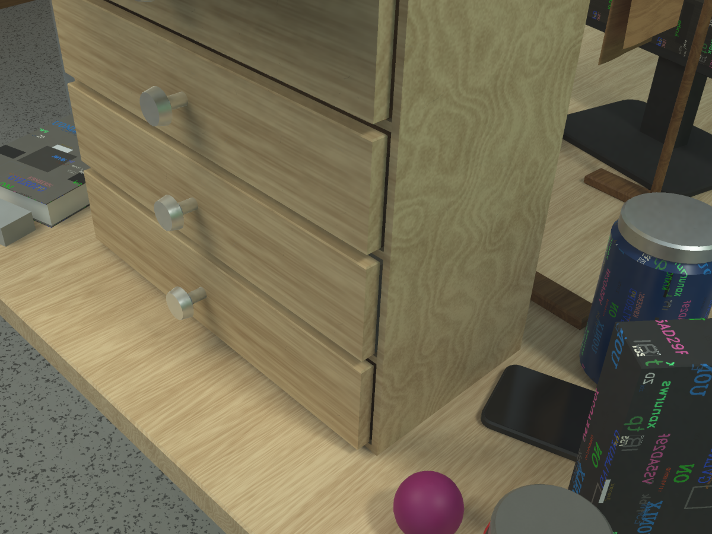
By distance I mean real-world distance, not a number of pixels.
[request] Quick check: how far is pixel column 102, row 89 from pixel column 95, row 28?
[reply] roughly 5.2 cm
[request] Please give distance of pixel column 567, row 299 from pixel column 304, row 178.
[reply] roughly 33.2 cm
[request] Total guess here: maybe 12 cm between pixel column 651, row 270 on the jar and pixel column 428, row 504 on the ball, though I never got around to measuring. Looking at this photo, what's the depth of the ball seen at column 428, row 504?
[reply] roughly 50.2 cm
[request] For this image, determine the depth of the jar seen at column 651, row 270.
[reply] roughly 56.8 cm
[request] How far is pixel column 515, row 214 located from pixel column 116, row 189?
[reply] roughly 36.2 cm
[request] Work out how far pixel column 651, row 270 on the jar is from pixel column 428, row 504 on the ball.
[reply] roughly 22.9 cm
